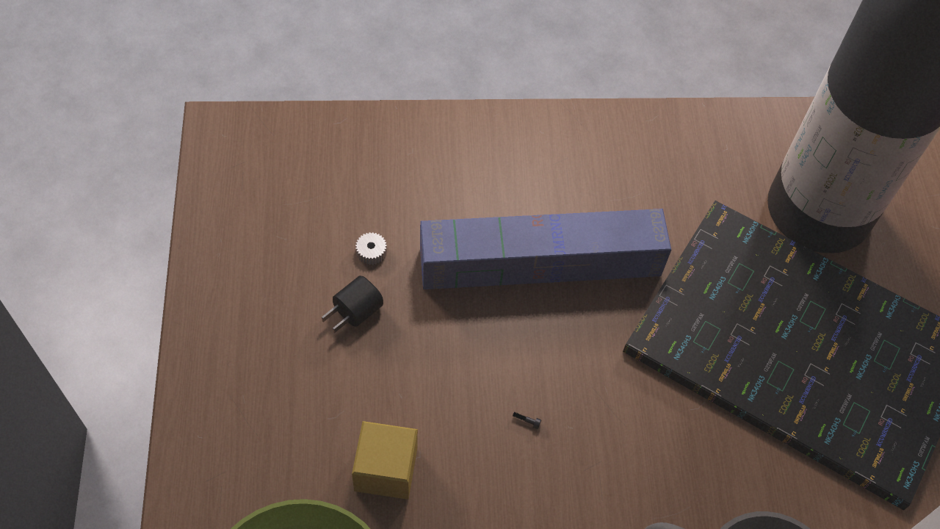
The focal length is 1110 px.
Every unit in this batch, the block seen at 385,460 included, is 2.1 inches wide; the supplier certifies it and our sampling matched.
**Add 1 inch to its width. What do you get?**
3.1 inches

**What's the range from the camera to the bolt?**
approx. 42.1 inches

